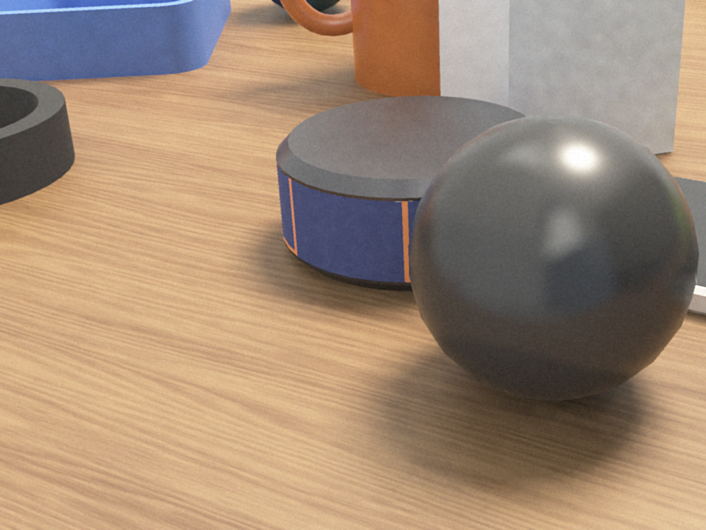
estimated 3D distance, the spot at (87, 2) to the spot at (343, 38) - 18.6 cm
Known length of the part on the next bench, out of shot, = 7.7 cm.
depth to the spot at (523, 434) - 24.4 cm
